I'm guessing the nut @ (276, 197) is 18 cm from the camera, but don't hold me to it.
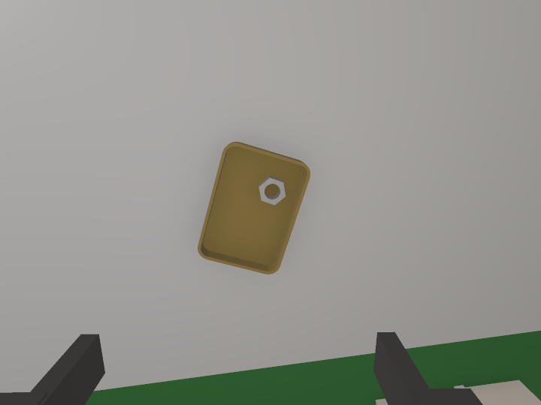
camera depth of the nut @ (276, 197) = 24.1 cm
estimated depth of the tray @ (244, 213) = 25.1 cm
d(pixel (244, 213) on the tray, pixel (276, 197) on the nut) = 3 cm
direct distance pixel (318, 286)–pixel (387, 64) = 19 cm
